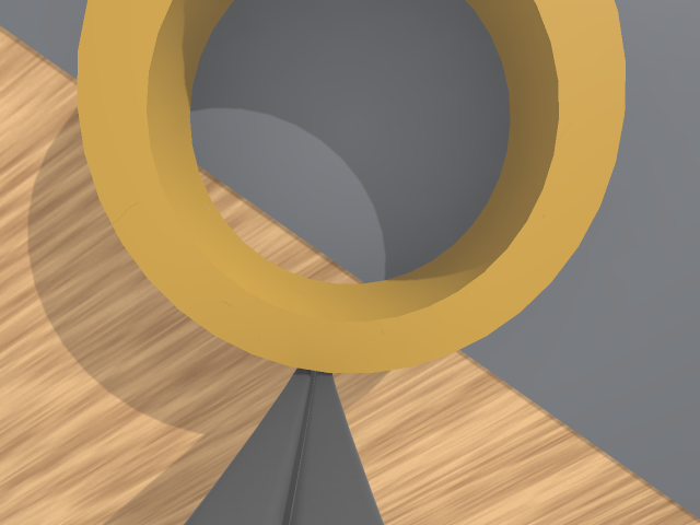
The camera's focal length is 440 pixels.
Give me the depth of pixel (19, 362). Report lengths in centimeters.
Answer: 12 cm
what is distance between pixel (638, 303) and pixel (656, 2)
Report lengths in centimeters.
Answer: 7.3 cm
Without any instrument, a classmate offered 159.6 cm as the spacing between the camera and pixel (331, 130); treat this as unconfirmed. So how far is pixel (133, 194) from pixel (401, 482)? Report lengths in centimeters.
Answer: 11.1 cm
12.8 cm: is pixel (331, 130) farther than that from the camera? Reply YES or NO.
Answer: NO
